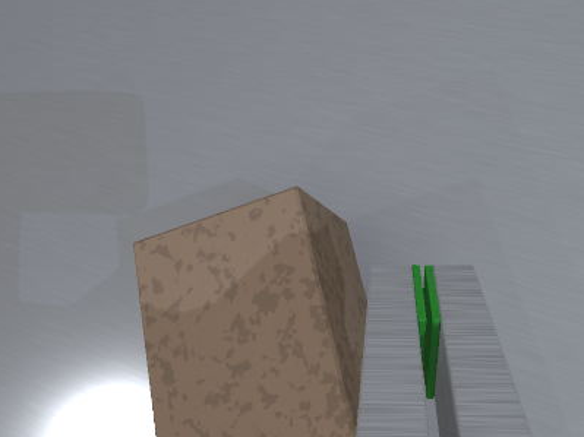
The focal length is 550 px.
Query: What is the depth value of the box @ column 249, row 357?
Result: approximately 148 millimetres
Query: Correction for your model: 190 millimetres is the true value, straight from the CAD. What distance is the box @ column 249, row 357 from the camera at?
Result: 190 millimetres
